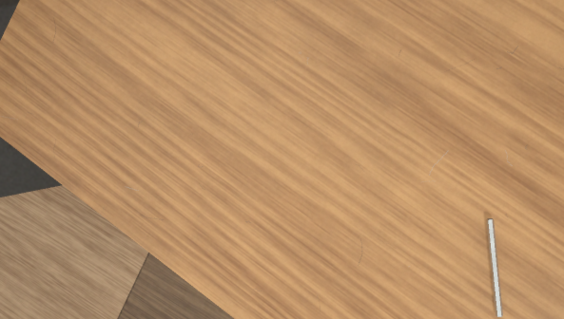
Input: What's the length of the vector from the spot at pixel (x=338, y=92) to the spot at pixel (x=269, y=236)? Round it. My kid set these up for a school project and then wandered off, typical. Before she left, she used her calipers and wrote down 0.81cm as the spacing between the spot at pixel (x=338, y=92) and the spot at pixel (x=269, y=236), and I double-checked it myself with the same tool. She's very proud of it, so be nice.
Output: About 11cm, going by the photo. Is 0.81cm a typo?
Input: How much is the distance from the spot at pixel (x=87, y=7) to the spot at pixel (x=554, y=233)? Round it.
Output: 35cm
